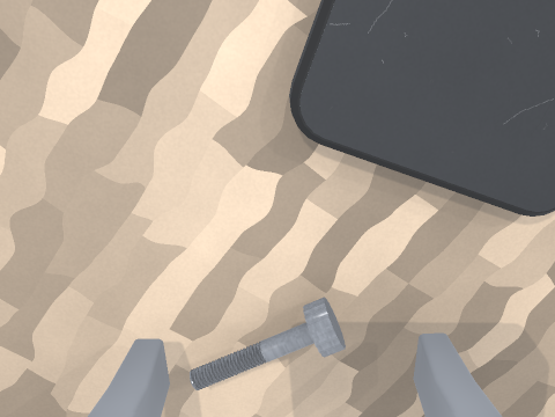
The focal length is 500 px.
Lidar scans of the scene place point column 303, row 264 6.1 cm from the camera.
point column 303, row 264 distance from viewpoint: 6.1 cm.
